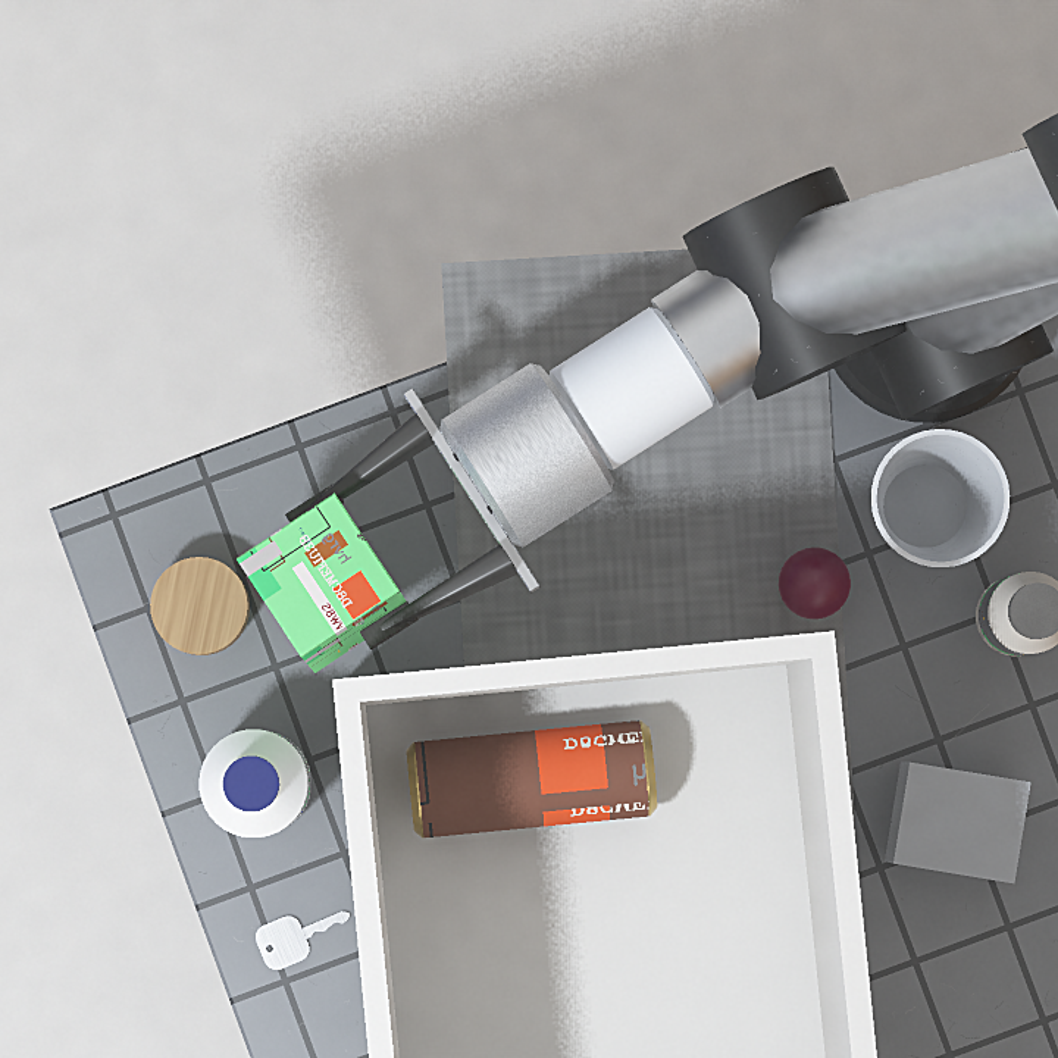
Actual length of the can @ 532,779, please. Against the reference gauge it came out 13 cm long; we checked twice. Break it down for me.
Real size = 13.0 cm (from the question)
Answer: 13.0 cm
